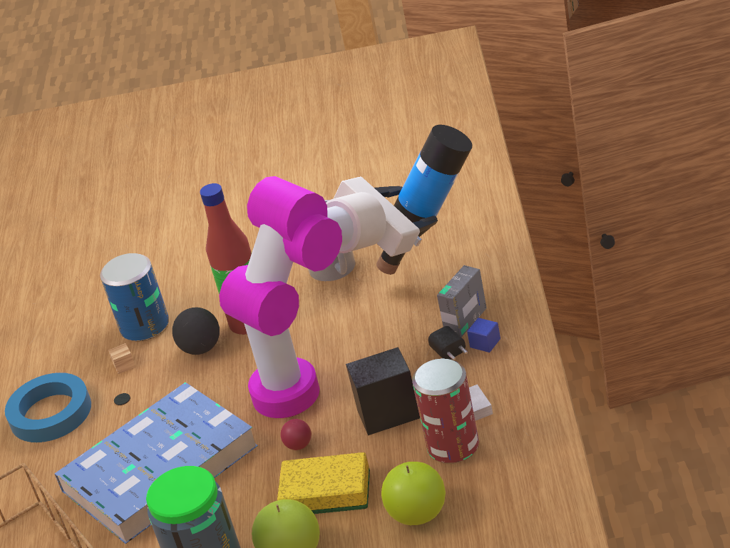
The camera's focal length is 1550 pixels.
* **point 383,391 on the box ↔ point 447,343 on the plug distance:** 0.5 feet
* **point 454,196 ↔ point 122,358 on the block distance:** 1.9 feet
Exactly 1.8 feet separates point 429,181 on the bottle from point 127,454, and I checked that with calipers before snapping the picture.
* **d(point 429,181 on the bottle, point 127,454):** 1.8 feet
